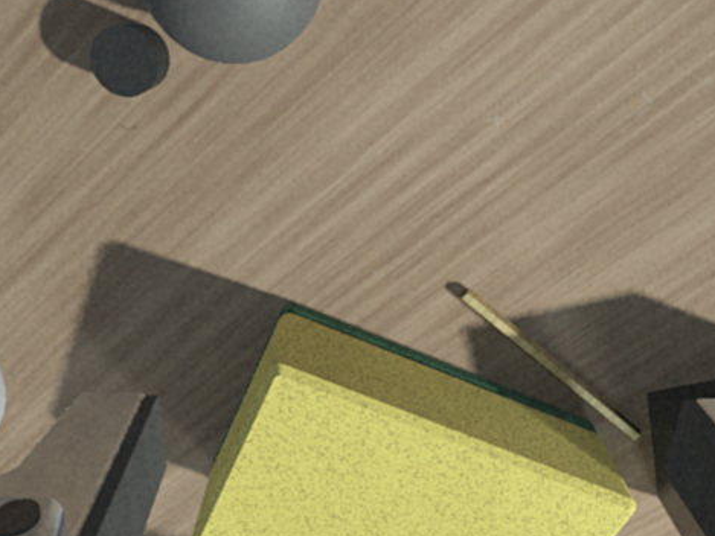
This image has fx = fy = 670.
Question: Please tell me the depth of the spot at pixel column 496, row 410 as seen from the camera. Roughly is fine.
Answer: ~18 cm

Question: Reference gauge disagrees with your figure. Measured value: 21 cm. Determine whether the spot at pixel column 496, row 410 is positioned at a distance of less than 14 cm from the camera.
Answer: no

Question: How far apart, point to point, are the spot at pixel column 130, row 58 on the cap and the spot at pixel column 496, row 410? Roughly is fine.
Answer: ~15 cm

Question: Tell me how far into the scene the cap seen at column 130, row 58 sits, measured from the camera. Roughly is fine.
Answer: ~17 cm

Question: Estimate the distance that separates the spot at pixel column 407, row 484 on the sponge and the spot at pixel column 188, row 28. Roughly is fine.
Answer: ~14 cm

